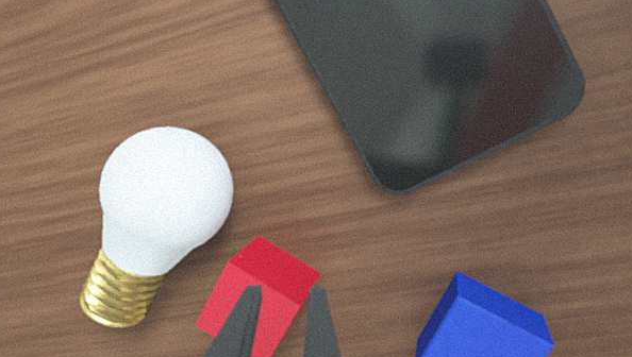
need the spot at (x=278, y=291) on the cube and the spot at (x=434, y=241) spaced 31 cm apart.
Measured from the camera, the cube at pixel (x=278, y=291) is 17.6 cm away.
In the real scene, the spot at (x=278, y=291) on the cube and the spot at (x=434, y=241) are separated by 6 cm, point to point.
